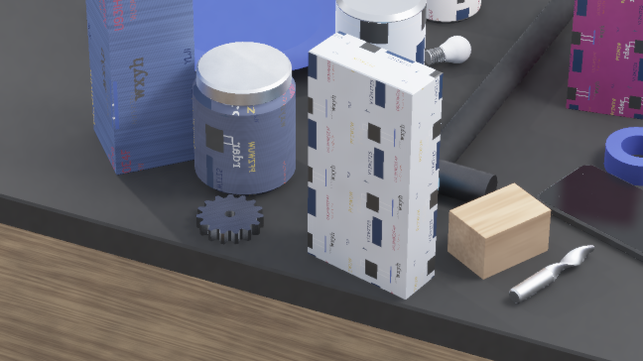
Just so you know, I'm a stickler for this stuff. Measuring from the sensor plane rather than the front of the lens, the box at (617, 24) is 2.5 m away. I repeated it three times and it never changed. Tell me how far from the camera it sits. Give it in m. That's 2.5 m.
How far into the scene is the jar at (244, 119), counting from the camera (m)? The depth is 2.37 m.
